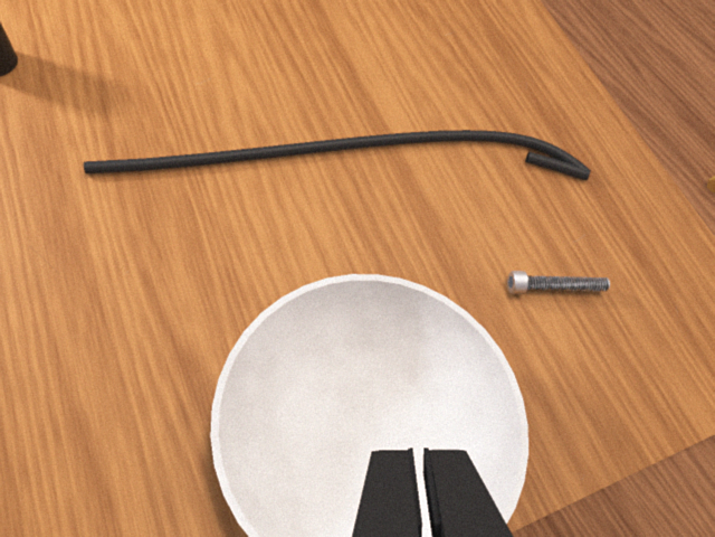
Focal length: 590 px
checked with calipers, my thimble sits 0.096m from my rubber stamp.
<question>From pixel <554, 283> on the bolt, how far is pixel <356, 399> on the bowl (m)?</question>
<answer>0.125</answer>
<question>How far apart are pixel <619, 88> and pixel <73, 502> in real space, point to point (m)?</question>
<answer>0.406</answer>
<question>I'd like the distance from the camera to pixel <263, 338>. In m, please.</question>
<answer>0.264</answer>
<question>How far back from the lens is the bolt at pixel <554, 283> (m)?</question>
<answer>0.319</answer>
